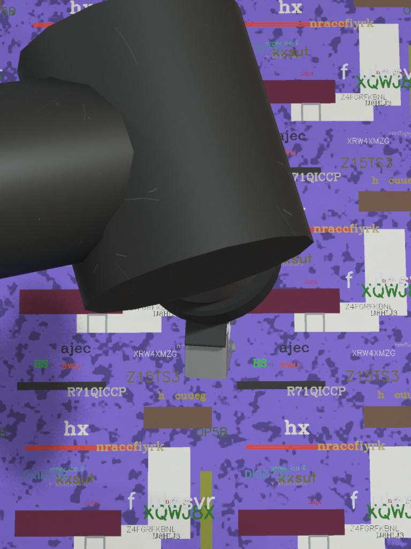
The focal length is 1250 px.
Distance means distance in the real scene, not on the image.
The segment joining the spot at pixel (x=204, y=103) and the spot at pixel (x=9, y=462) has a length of 61.6 centimetres.
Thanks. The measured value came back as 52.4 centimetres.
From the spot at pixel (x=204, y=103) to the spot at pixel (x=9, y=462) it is 52.4 centimetres.
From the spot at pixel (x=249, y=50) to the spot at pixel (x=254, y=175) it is 4 centimetres.
